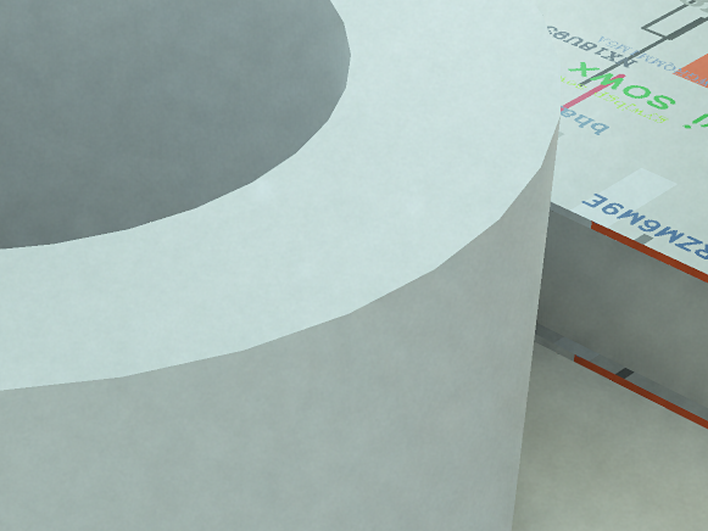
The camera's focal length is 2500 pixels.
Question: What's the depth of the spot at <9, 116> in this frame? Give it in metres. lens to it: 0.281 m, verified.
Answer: 0.281 m

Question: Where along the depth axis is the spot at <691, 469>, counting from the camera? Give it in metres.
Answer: 0.264 m

